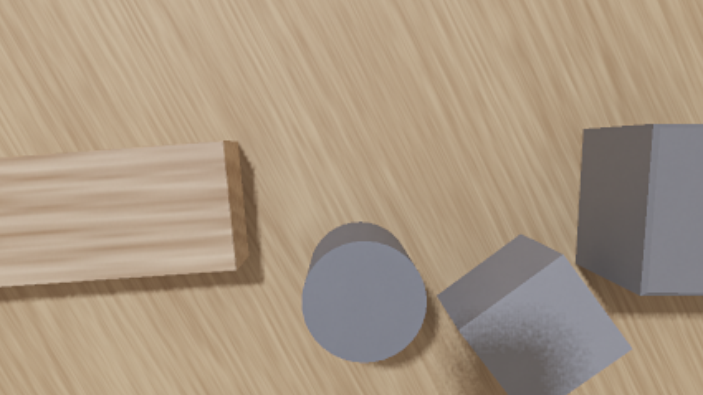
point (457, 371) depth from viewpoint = 22.7 cm
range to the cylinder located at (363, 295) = 17.7 cm
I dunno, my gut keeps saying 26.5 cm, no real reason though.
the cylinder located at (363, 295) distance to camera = 17.7 cm
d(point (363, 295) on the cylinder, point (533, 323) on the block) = 5.5 cm
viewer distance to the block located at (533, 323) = 18.1 cm
